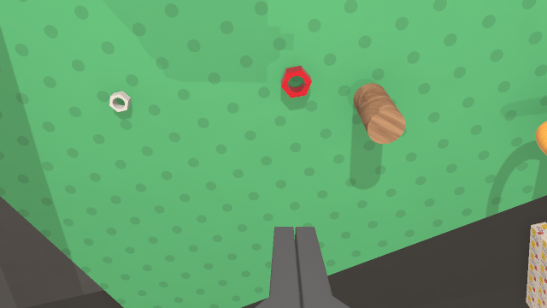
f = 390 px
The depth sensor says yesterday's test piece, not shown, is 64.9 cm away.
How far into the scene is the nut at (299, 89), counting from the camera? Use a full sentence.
The z-distance from the camera to the nut at (299, 89) is 28.8 cm.
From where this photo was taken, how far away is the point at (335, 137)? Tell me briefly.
The depth at the point at (335, 137) is 31.6 cm.
